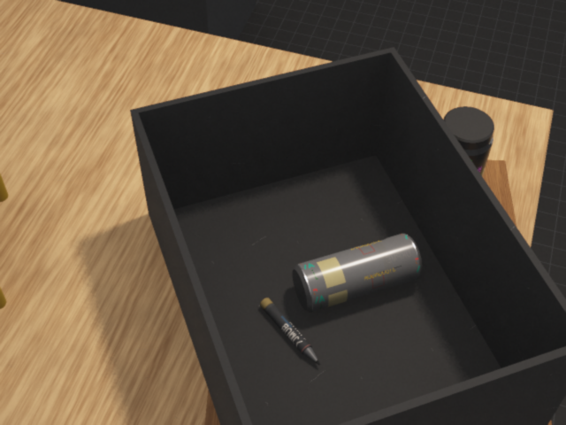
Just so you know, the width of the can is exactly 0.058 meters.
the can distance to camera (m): 1.008
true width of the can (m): 0.058
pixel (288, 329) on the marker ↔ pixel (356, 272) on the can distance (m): 0.107
